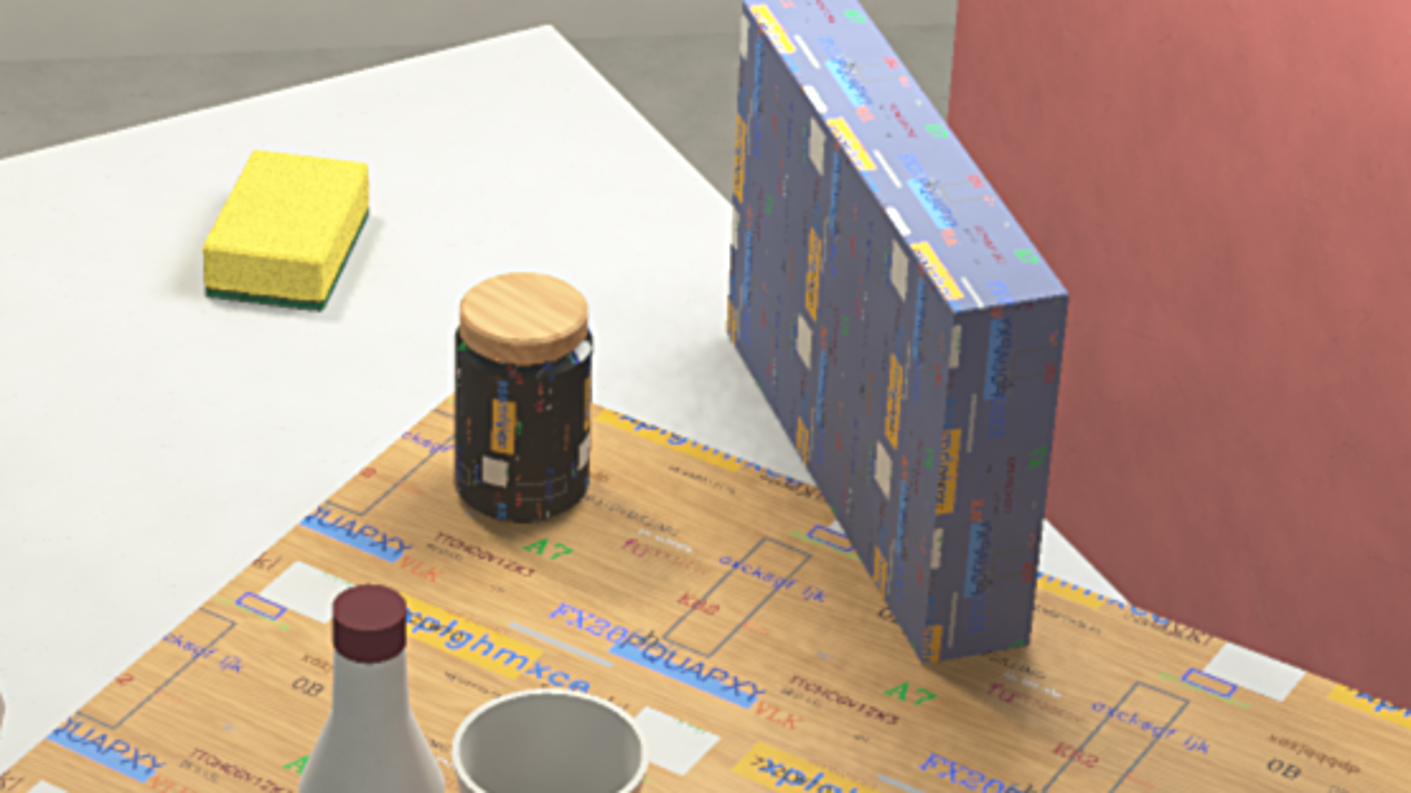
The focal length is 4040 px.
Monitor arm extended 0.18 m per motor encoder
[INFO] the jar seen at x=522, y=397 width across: 0.07 m
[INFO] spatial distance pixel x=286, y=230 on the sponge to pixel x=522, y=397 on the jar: 0.27 m
